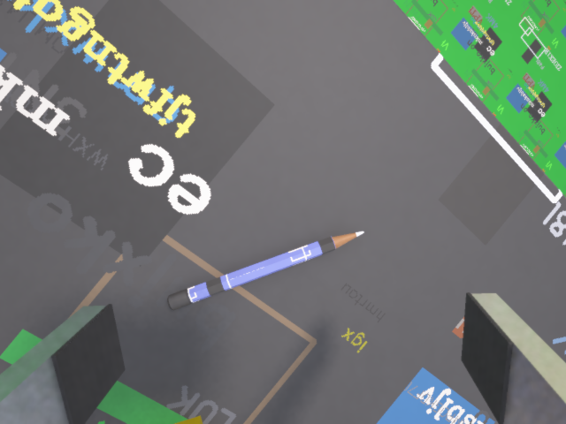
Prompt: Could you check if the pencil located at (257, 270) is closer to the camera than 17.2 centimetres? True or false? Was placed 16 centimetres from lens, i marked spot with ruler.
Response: True.

